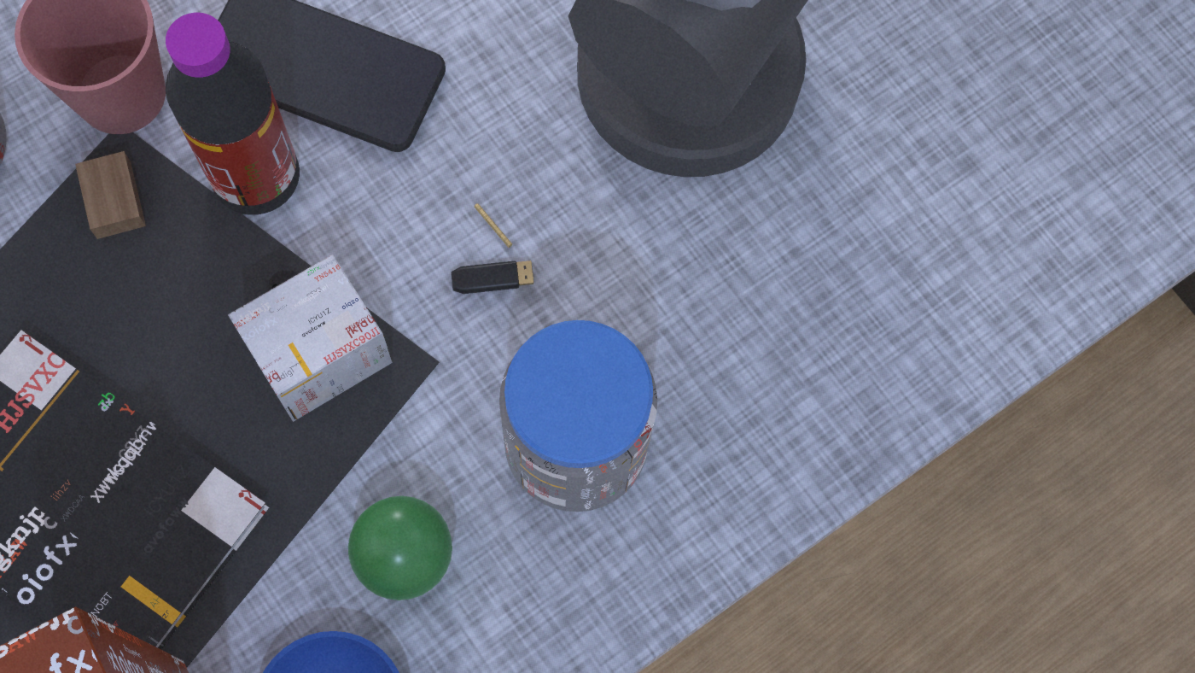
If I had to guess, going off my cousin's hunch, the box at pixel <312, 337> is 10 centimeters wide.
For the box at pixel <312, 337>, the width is 6.6 centimeters.
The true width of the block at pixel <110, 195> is 3.1 centimeters.
